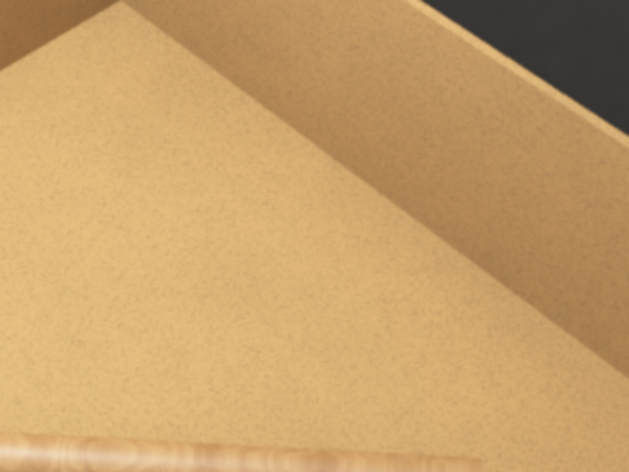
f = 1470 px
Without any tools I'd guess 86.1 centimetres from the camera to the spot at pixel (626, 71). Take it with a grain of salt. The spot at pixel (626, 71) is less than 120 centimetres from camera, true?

yep

